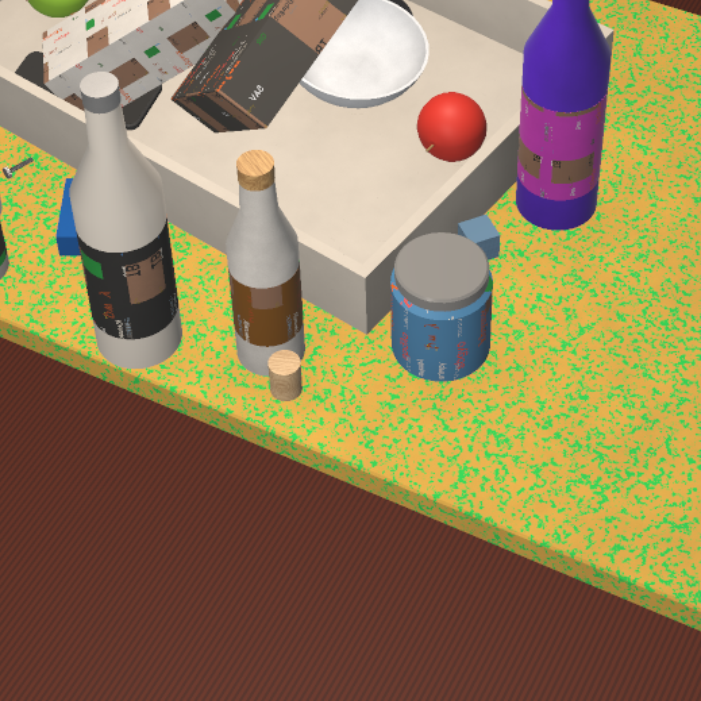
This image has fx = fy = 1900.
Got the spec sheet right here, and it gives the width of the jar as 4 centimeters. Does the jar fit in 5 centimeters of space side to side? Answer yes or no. yes
